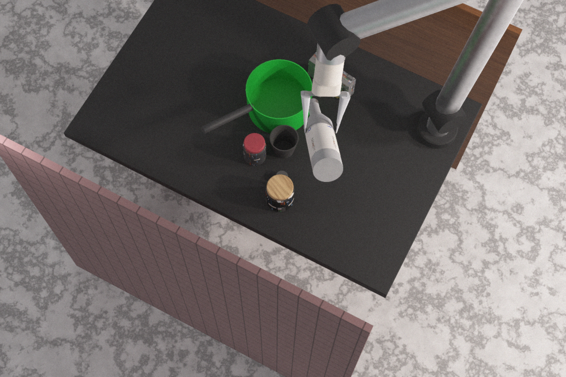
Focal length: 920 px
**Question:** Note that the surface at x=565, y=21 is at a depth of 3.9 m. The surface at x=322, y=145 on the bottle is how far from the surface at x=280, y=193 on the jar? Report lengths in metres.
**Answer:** 0.36 m

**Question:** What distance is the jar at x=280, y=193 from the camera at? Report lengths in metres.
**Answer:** 2.63 m

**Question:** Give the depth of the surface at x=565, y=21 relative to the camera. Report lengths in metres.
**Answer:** 3.9 m

